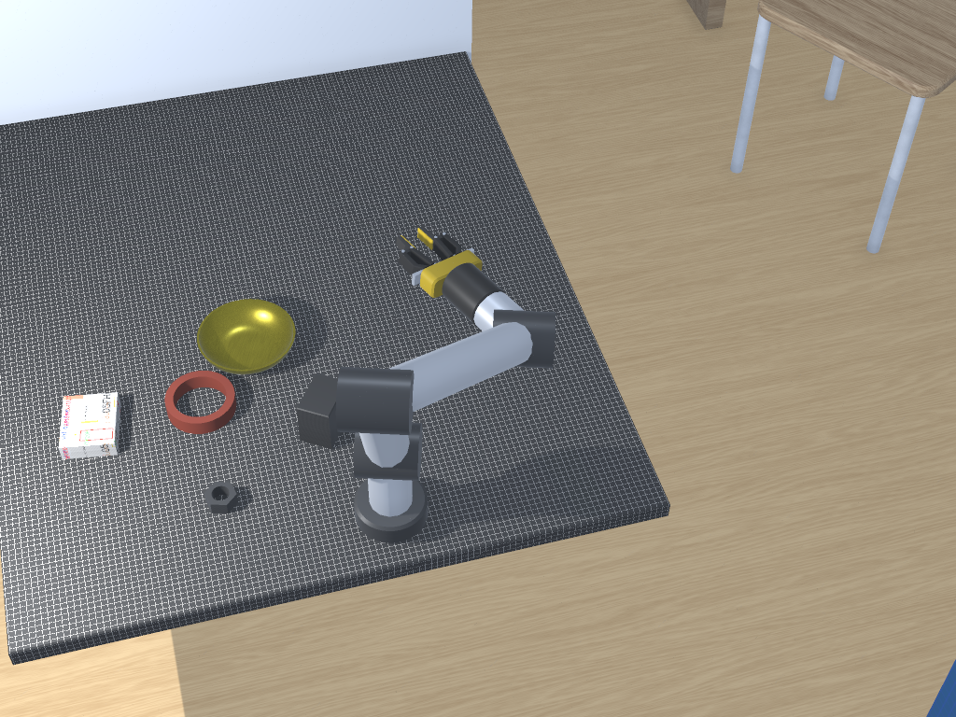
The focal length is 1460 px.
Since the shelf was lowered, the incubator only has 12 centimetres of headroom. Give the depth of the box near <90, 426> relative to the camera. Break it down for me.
Actual size ≈ 8.0 cm
Opposite edges: (61, 428), (119, 423)
Size in the image = √((119 - 61)² + (428 - 423)²) = 58 px
Depth = focal length · actual size / size in the image = 1460 · 8.0 / 58 = 201.4 cm
